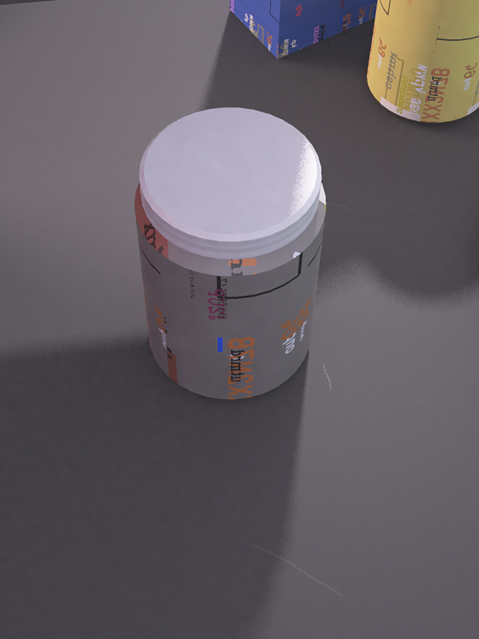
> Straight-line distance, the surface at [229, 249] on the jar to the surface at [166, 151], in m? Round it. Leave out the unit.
0.05
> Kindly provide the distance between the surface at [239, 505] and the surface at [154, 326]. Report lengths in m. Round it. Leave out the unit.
0.09
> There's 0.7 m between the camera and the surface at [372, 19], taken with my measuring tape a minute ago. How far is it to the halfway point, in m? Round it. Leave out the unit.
0.35
